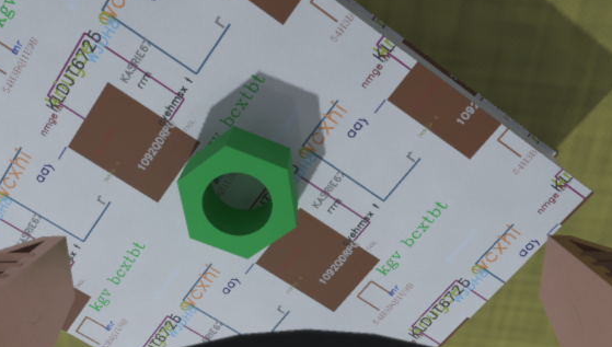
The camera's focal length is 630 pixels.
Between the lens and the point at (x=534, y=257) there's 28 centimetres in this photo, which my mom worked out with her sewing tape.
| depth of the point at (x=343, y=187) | 23 centimetres. |
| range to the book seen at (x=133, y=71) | 21 centimetres. |
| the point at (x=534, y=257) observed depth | 28 centimetres. |
